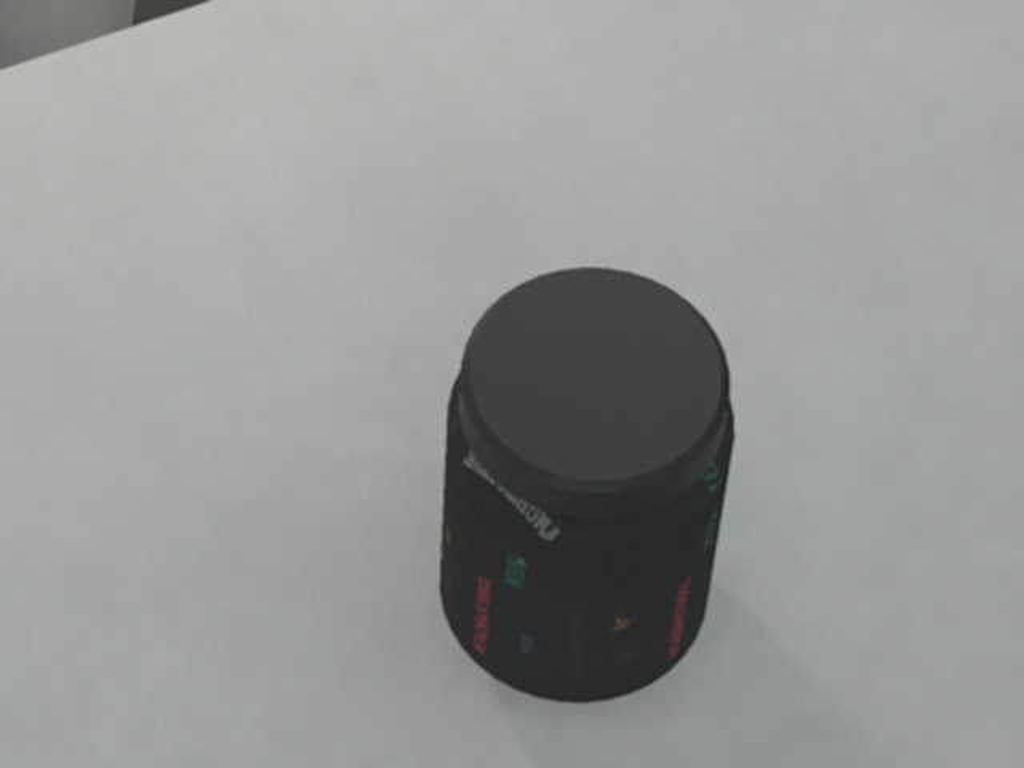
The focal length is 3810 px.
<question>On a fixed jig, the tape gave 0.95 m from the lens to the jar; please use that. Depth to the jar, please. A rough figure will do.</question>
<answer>0.95 m</answer>
